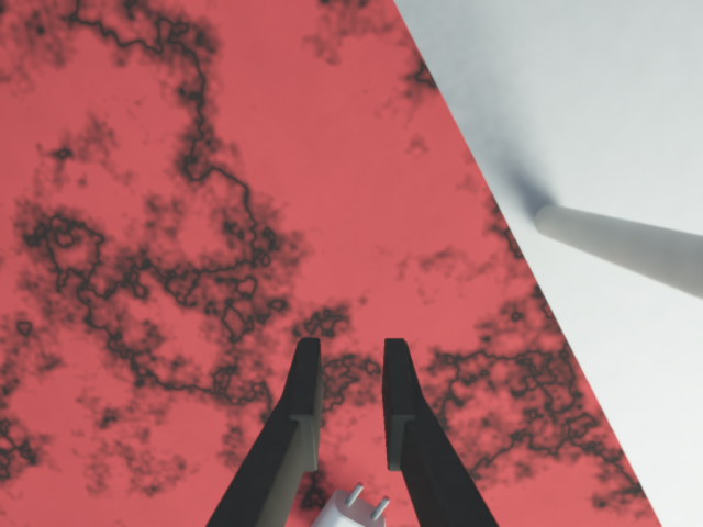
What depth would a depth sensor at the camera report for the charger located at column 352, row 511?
26 cm, roughly.
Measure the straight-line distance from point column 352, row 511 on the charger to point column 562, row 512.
I'd say 13.7 cm.
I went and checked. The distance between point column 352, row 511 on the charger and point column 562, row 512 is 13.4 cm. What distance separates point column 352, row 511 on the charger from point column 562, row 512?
I get 13.4 cm.
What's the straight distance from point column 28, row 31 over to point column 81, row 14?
It comes to 3.1 cm.
